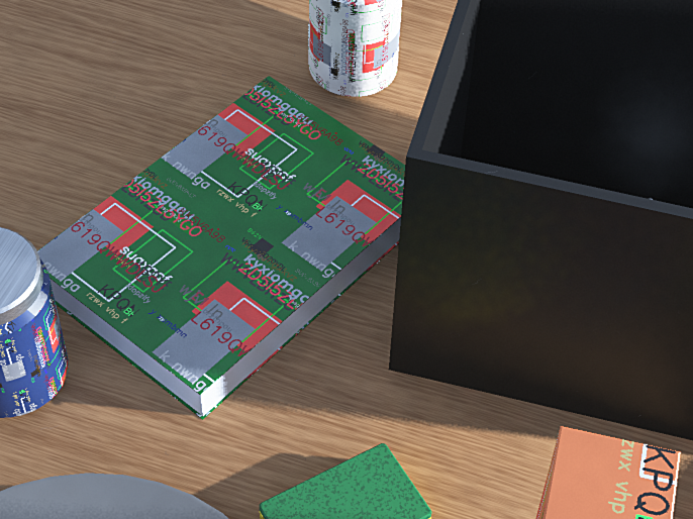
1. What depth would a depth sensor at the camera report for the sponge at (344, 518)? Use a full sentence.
The camera sees the sponge at (344, 518) at a depth of 912 millimetres.
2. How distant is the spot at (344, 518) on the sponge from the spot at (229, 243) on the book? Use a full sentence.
The Euclidean distance from the spot at (229, 243) on the book to the spot at (344, 518) on the sponge measures 231 millimetres.
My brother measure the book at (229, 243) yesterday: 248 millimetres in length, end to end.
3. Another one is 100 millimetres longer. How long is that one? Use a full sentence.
That comes to 348 millimetres.
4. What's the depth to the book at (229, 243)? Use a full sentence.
The z-distance from the camera to the book at (229, 243) is 1029 millimetres.
